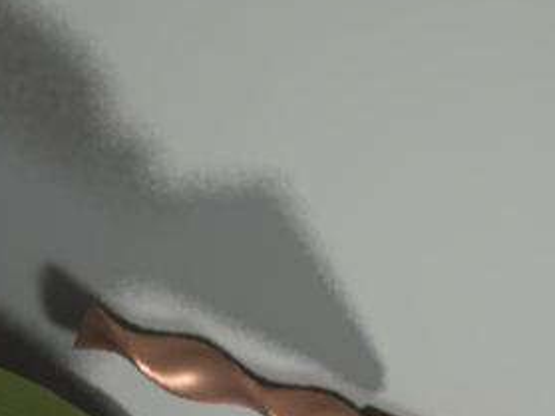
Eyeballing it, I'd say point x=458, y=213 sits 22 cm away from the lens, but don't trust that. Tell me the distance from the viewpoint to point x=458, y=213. 19 cm
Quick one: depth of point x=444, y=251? 19.1 cm
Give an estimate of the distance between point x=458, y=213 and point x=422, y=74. 3.2 cm
